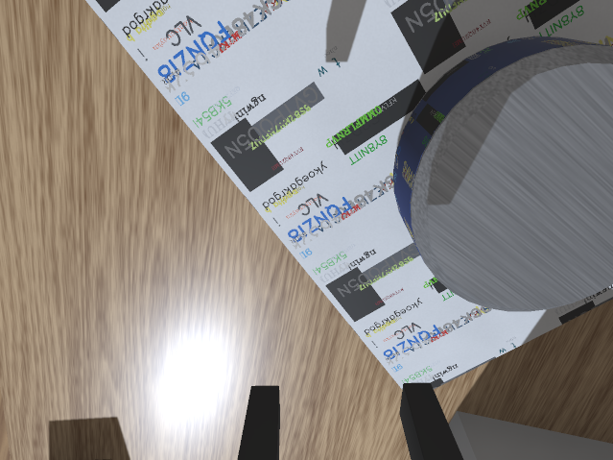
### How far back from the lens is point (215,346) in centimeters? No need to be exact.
Point (215,346) sits about 22 cm away.

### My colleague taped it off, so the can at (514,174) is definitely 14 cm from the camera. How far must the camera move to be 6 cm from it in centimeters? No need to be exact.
That comes to 8 cm.

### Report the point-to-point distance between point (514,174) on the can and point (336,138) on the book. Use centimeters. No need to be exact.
6 cm

